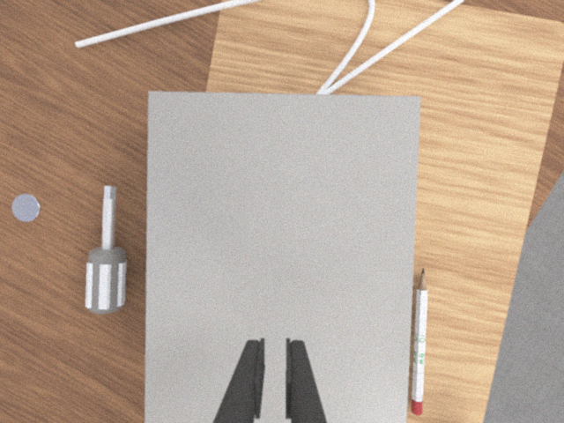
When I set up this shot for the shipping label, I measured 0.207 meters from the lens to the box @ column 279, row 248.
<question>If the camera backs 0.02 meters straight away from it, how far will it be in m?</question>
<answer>0.227 meters.</answer>
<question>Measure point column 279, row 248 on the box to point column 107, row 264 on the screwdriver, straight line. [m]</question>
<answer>~0.139 meters.</answer>
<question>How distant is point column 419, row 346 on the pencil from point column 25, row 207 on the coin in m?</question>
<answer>~0.335 meters.</answer>
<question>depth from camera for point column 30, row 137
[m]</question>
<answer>~0.281 meters.</answer>
